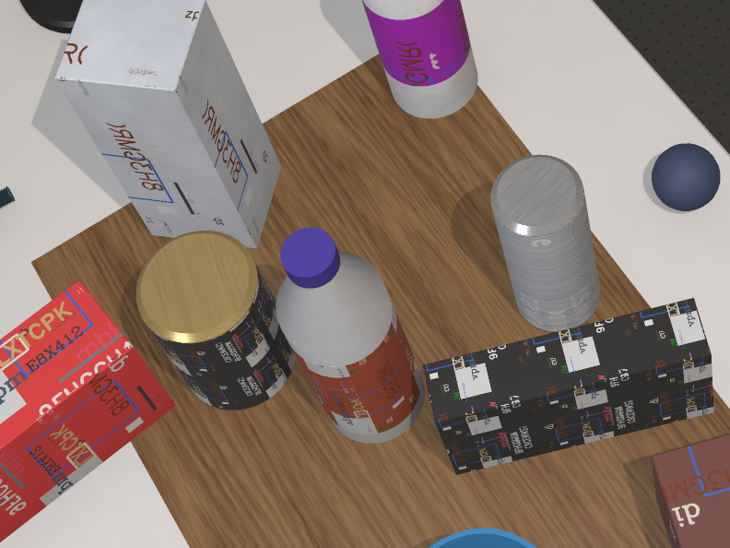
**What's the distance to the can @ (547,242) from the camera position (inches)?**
39 inches

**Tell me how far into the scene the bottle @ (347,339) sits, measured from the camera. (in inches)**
38 inches

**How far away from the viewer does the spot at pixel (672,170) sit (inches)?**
42.9 inches

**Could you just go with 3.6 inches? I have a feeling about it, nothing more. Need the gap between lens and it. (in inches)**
42.9 inches

